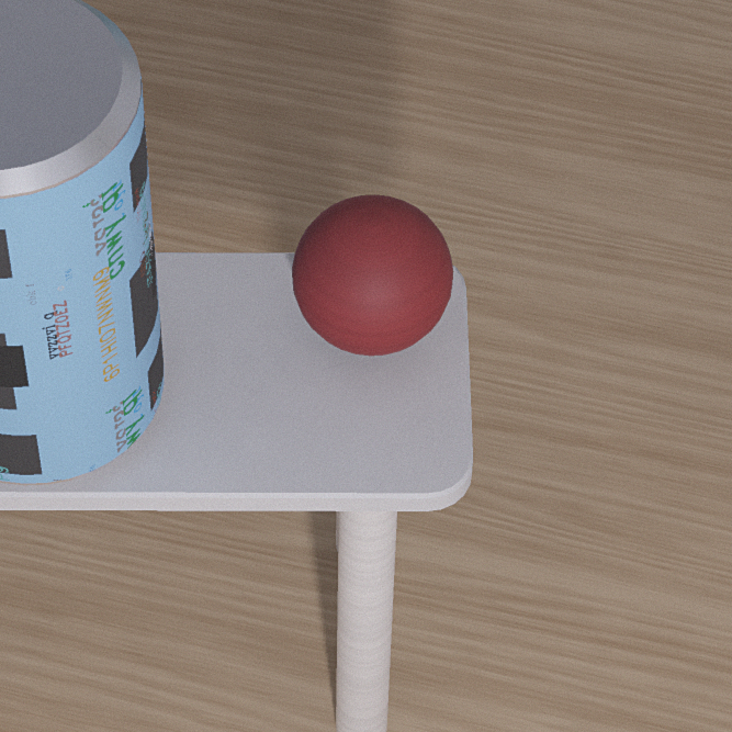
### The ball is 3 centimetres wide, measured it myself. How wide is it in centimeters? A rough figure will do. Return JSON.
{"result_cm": 3}

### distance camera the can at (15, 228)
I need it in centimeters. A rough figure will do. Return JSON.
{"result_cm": 40}

